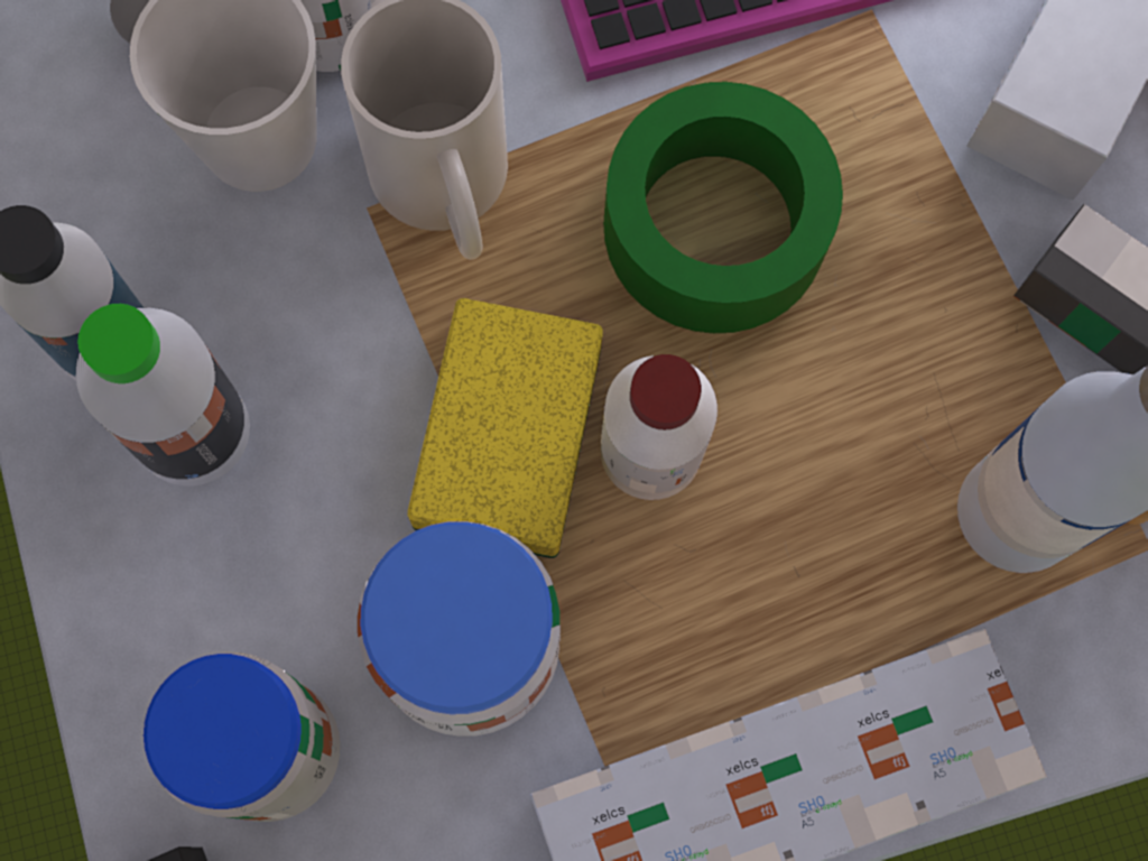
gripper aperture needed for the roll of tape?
11.1 cm
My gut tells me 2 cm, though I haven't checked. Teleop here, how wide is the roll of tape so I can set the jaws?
11.1 cm
